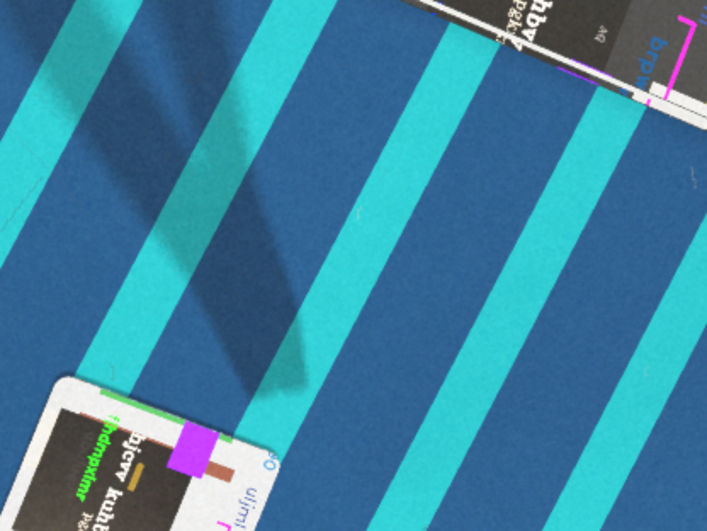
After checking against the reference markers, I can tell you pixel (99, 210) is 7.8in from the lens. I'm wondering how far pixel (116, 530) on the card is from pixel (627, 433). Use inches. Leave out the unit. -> 5.8
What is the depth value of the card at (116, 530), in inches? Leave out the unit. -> 8
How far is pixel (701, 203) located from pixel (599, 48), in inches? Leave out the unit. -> 2.2
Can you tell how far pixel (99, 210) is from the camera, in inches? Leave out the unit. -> 7.8
